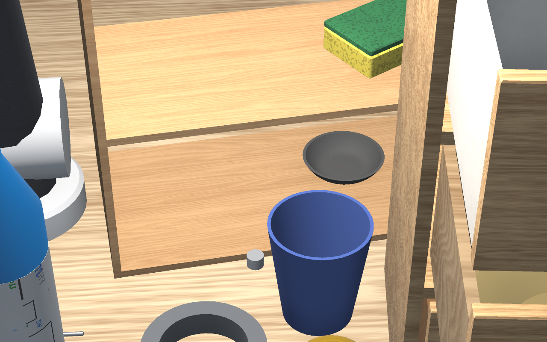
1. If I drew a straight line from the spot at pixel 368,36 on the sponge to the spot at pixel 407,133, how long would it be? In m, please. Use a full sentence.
The distance from the spot at pixel 368,36 on the sponge to the spot at pixel 407,133 is 0.194m.
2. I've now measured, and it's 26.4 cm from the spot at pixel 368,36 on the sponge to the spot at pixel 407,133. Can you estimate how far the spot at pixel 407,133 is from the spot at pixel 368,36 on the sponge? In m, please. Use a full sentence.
Going straight from the spot at pixel 368,36 on the sponge to the spot at pixel 407,133 covers 0.264m.
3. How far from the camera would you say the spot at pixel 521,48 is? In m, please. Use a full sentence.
The depth of the spot at pixel 521,48 is 1.03m.
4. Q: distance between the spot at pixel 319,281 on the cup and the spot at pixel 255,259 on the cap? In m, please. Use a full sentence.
A straight line from the spot at pixel 319,281 on the cup to the spot at pixel 255,259 on the cap would be 0.172m long.
